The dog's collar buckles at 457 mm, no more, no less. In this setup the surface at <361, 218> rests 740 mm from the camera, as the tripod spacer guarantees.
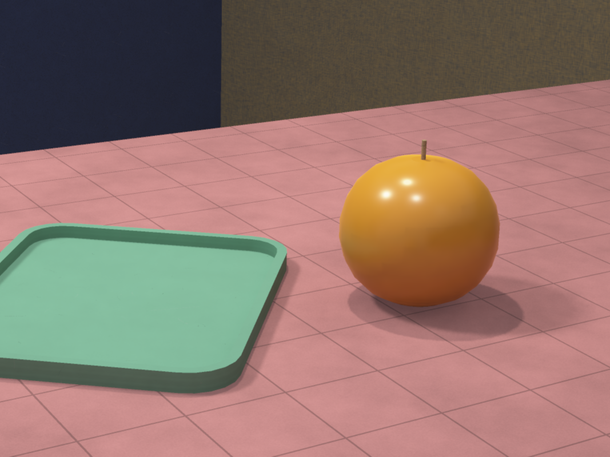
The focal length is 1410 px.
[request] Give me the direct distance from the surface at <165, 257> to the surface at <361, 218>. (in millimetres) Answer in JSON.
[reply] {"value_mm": 140}
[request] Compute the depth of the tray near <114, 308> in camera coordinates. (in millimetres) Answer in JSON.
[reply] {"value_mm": 746}
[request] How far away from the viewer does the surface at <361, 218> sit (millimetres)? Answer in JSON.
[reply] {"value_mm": 740}
